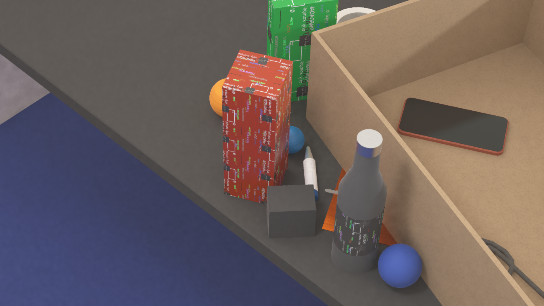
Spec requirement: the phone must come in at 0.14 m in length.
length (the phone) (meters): 0.16
